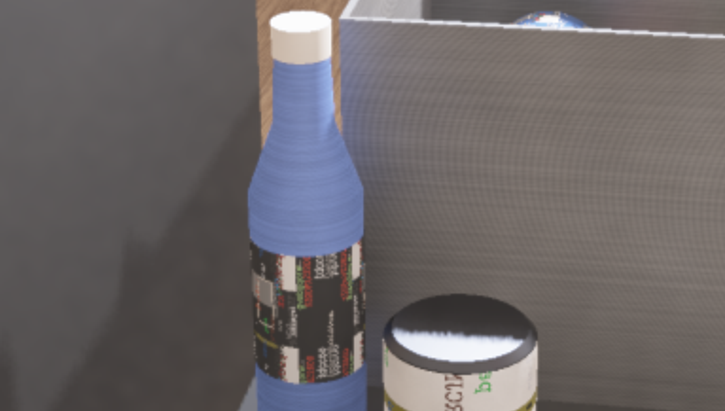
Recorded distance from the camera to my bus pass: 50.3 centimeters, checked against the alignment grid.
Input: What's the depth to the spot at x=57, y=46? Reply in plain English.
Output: The range from the camera to the spot at x=57, y=46 is 151.9 centimeters.
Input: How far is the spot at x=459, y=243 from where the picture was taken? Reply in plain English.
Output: Seen from the camera, the spot at x=459, y=243 lies at a depth of 95.5 centimeters.
